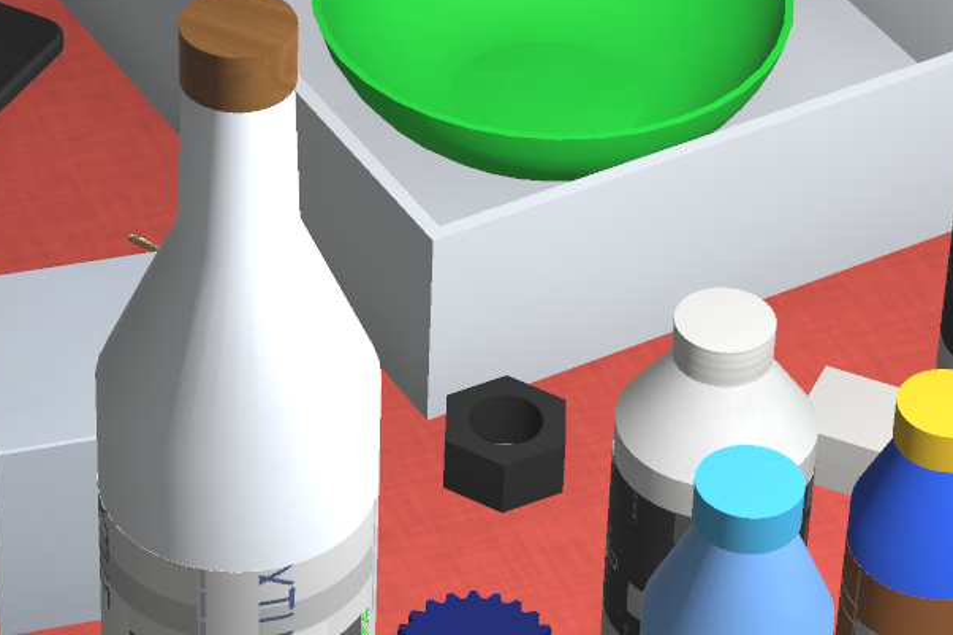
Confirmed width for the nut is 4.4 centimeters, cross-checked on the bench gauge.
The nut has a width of 4.4 centimeters.
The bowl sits 187.8 centimeters from the camera.
